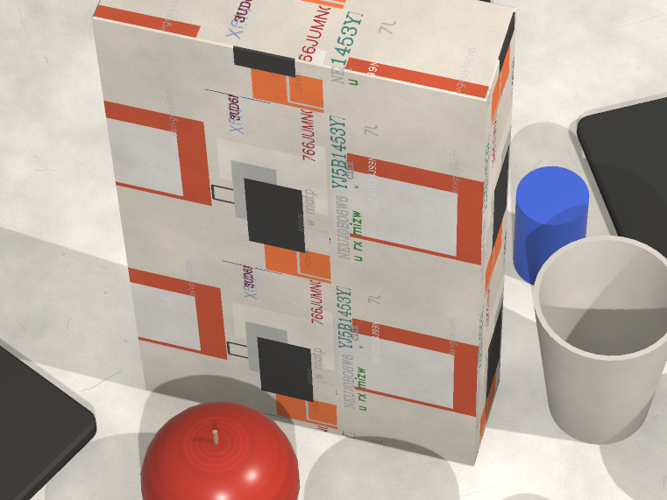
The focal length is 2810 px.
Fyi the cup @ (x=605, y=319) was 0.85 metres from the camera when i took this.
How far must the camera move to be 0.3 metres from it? Going by the figure you gave, it's 0.55 metres.
